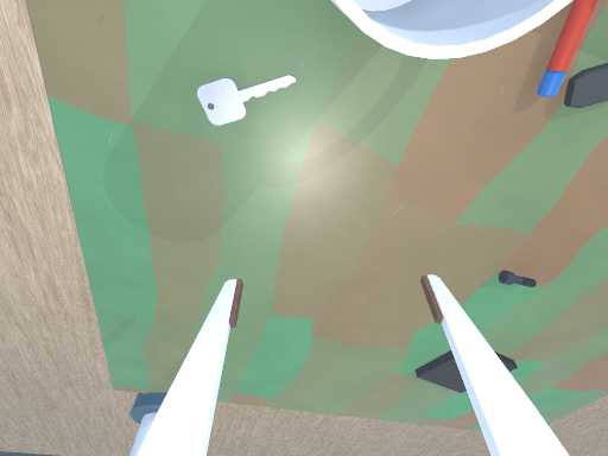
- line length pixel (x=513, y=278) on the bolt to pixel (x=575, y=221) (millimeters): 64
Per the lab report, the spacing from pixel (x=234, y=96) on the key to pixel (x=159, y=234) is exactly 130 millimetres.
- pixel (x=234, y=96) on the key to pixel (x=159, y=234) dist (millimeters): 130
